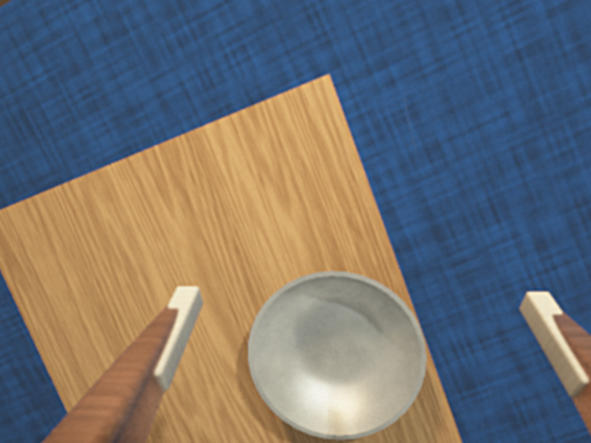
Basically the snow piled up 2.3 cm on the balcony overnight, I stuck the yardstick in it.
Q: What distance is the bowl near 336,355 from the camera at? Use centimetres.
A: 24.6
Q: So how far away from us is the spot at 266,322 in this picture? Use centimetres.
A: 23.1
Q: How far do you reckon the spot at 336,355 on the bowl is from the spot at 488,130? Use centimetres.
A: 18.4
